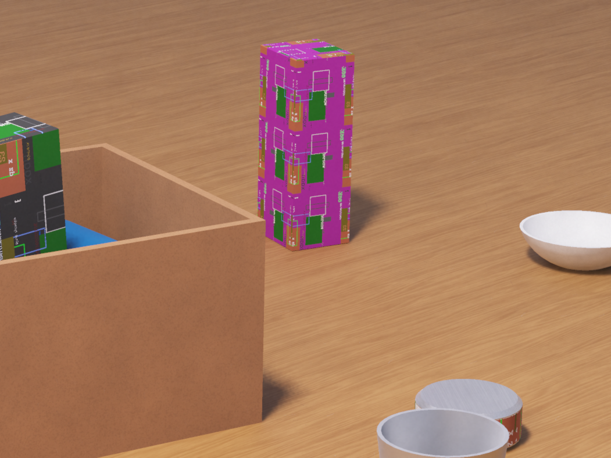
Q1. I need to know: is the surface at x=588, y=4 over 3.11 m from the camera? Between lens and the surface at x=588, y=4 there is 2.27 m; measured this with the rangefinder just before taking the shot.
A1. nope

